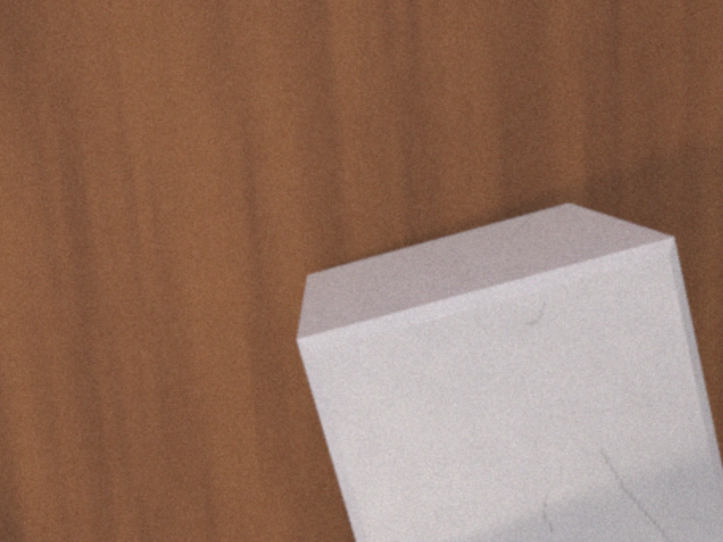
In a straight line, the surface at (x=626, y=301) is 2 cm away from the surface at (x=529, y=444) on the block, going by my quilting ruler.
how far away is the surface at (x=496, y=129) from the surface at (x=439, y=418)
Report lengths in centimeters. ~5.8 cm
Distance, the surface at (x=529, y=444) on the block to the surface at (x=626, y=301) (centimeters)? 2 cm
